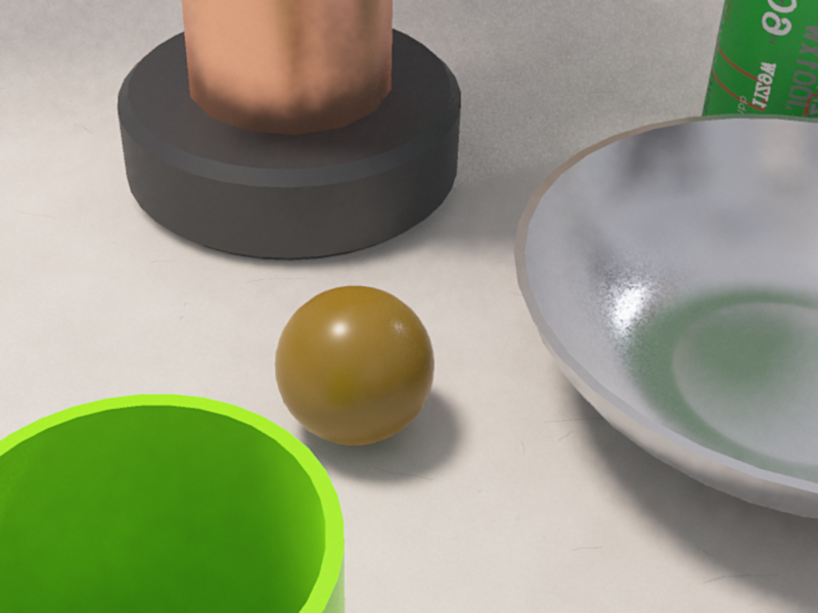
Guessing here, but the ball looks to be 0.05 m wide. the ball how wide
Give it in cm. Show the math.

Depth: about 32.8 cm
Edge pixels: (275, 365), (434, 365)
Size in the image = 434 - 275 = 159 px
Focal length: about 1260 px
Real size = depth * size in the image / focal length = 32.8 * 159 / 1260 = 4.1 cm
